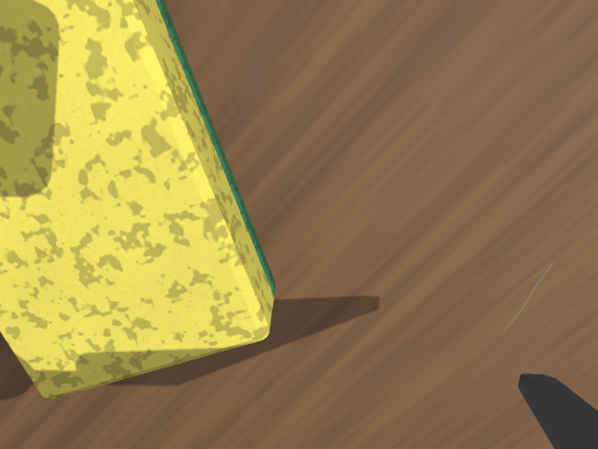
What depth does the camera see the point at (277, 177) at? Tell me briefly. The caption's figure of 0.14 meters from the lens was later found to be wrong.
About 0.11 meters from the camera.

